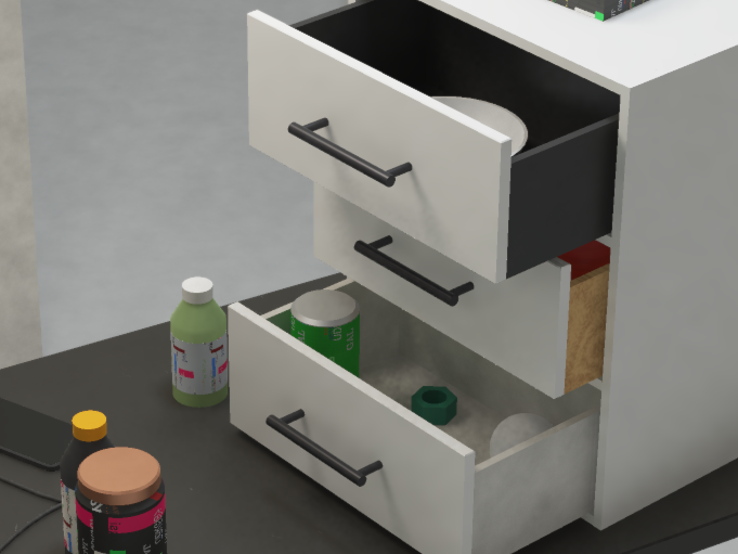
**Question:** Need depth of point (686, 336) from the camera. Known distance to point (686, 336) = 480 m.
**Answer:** 480 m can't be right. It looks like about 2.37 m.

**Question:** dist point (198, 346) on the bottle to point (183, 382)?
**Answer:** 0.05 m

